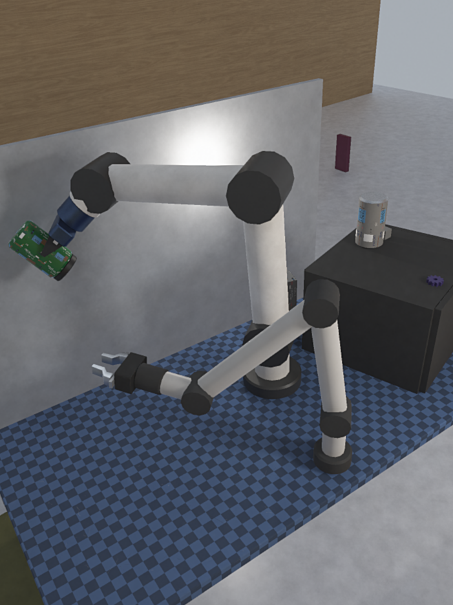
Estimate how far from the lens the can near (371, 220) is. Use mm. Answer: 1287 mm
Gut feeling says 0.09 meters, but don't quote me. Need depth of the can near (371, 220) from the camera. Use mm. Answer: 1287 mm
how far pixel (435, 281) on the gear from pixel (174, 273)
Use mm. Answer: 810 mm
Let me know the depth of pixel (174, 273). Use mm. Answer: 1708 mm
